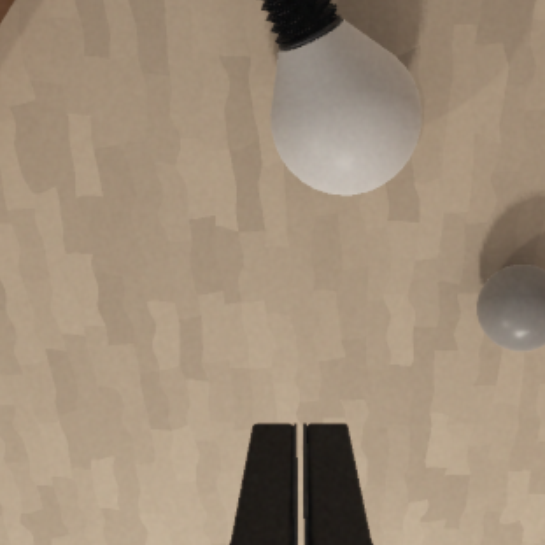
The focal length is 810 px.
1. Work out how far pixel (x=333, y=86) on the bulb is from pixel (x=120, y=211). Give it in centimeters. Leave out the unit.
12.6
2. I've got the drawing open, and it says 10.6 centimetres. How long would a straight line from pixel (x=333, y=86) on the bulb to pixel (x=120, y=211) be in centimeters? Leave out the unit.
10.6
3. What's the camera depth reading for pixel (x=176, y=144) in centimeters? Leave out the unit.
30
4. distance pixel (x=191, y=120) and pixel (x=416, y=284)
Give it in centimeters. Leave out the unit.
10.8
